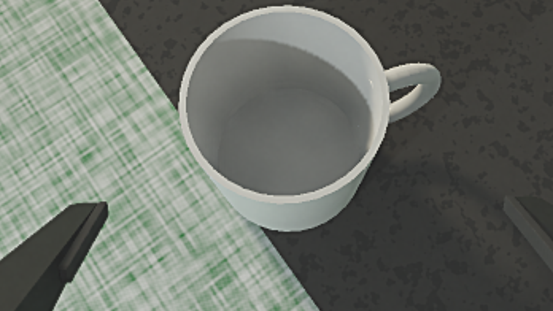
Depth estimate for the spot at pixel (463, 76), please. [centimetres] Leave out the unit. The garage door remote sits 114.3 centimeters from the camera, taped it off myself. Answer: 32.7
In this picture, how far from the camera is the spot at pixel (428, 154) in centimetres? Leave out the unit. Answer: 31.6
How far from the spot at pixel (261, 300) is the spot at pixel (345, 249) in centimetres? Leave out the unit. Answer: 5.4
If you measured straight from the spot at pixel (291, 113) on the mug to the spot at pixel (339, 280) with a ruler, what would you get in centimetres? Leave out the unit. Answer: 10
